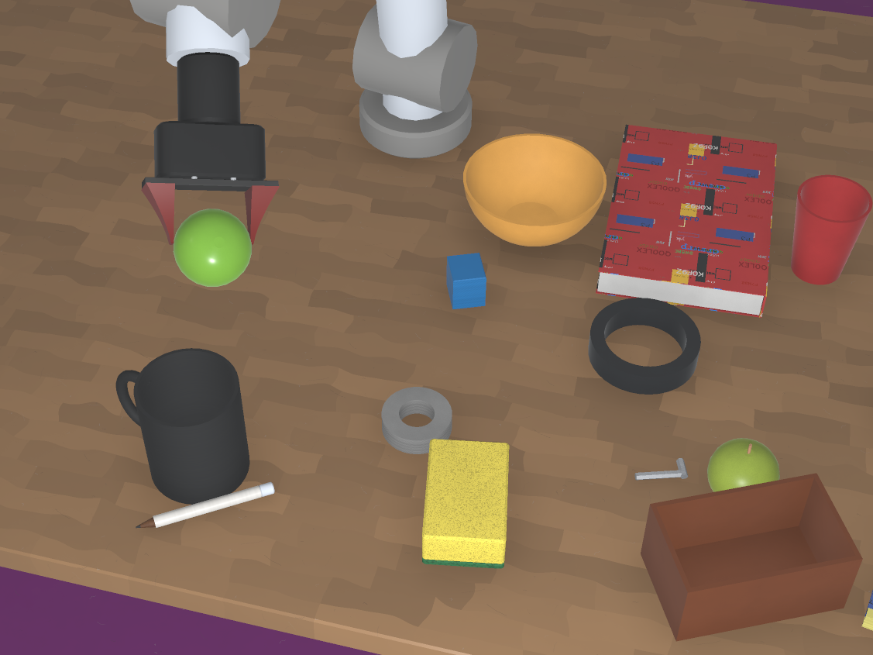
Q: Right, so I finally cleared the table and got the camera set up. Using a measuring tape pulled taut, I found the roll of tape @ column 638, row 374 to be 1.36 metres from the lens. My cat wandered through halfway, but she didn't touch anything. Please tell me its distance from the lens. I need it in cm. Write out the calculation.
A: Depth ≈ 136.0 cm (from the question)
No estimate is needed, so the answer is 136.0 cm.
